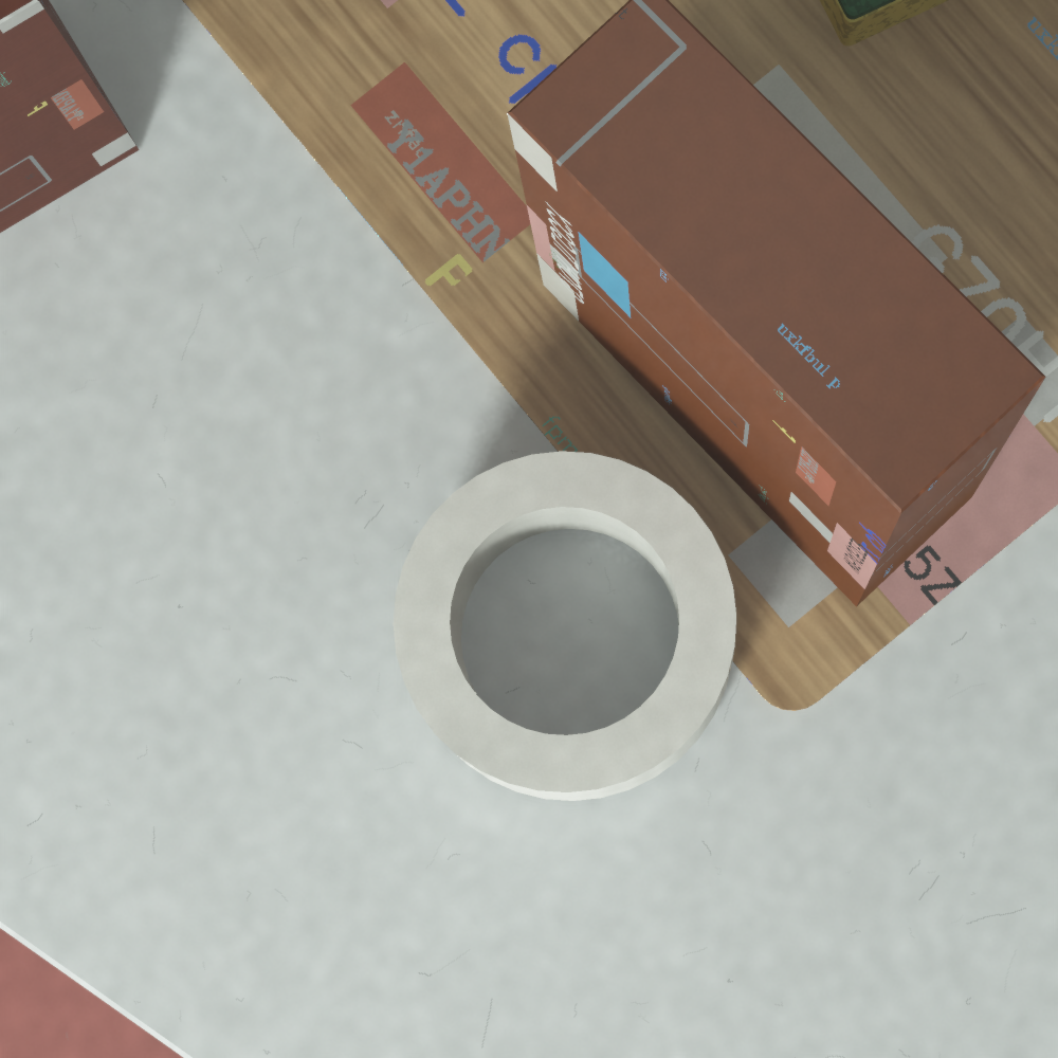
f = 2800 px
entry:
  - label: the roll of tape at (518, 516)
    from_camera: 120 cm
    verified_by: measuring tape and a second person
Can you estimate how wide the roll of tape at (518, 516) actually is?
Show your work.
Distance = 120.0 cm (given)
Opposite edges: (445, 501), (690, 747)
Apparent size = sqrt((690 - 445)^2 + (747 - 501)^2) = 347 px
Physical size = distance * apparent size / focal length = 120.0 * 347 / 2800 = 14.9 cm
